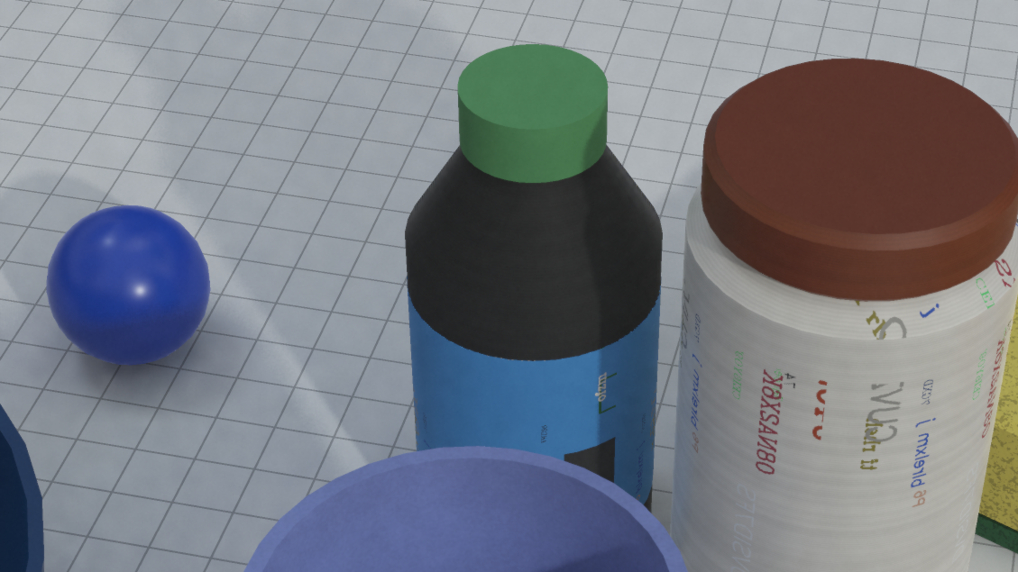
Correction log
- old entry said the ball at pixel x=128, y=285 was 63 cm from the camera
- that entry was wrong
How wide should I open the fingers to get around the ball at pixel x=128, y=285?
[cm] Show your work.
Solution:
Distance ~ 54.1 cm
Opposite edges: (47, 285), (209, 285)
Size in pixels = 209 - 47 = 162 px
Focal length ~ 2210 px
Actual size = distance * size in pixels / focal length = 54.1 * 162 / 2210 = 4.0 cm
